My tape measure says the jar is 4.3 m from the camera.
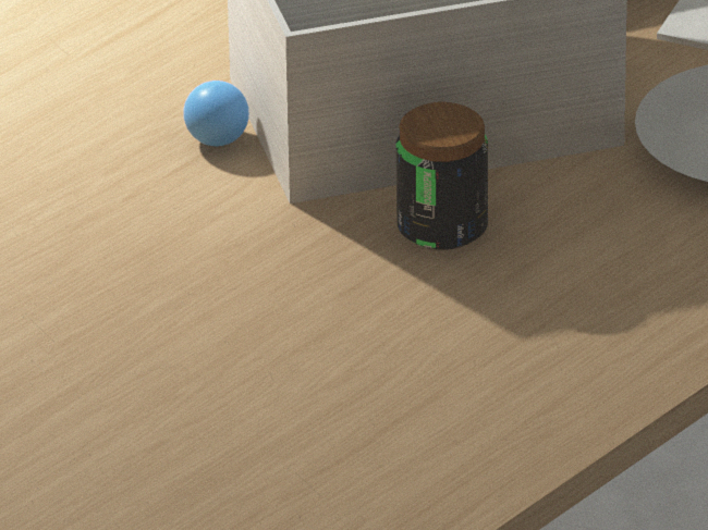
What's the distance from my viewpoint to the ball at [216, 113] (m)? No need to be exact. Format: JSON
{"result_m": 4.4}
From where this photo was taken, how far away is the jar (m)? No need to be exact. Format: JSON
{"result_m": 4.3}
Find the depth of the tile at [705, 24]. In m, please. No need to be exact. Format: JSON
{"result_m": 4.6}
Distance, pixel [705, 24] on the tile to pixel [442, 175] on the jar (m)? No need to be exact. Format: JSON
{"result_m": 0.4}
